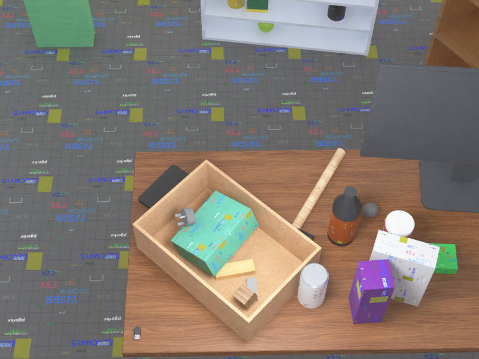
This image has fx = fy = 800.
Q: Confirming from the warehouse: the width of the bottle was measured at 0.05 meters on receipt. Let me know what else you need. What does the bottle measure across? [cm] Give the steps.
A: Physical size ≈ 5.0 cm (from the question)
Answer: 5.0 cm
